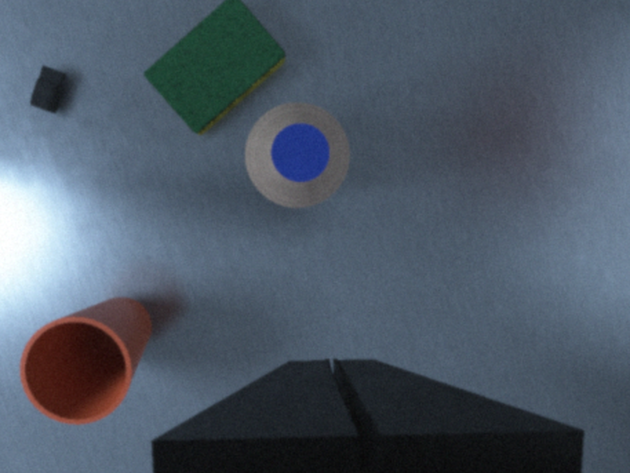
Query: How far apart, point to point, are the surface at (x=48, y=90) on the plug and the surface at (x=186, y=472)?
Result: 0.404 m
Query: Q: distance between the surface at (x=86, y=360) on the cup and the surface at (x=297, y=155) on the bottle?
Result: 0.233 m
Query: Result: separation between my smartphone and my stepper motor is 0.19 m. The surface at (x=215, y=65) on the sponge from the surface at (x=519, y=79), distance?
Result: 0.228 m
